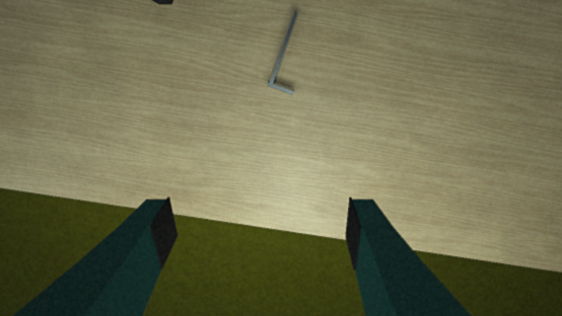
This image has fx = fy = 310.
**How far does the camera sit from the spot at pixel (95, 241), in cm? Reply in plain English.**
The spot at pixel (95, 241) sits 158.2 centimeters from the camera.

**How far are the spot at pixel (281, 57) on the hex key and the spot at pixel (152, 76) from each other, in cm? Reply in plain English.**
Measured point to point, the spot at pixel (281, 57) on the hex key and the spot at pixel (152, 76) are 13.9 centimeters apart.

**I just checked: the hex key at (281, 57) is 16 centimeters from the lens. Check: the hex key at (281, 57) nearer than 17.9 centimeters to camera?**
Yes

